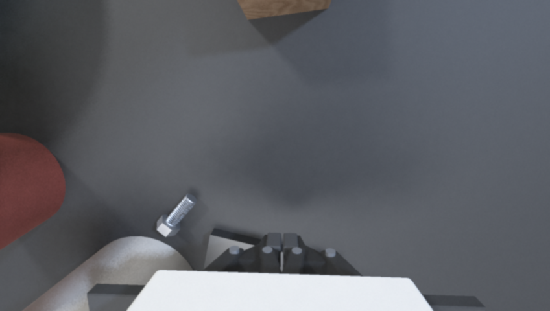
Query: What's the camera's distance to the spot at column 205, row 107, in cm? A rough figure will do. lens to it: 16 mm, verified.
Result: About 16cm, going by the photo. Is 16 mm a typo?
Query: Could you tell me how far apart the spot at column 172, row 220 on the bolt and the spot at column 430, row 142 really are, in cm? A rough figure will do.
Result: 16cm
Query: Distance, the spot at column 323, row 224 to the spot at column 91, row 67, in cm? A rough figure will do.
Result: 17cm
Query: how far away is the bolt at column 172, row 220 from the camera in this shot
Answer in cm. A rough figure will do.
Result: 16cm
